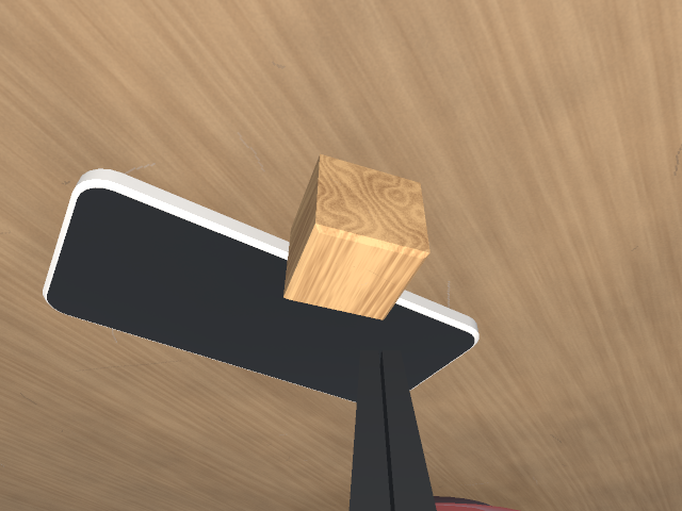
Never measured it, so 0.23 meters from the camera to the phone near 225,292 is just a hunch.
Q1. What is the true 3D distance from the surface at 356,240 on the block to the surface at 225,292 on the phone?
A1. Straight line: 0.074 meters.

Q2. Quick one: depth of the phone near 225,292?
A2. I'd estimate 0.193 meters.

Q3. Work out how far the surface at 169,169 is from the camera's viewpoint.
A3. Its depth is about 0.163 meters.

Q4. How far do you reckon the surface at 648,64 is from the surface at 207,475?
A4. Around 0.332 meters, point to point.

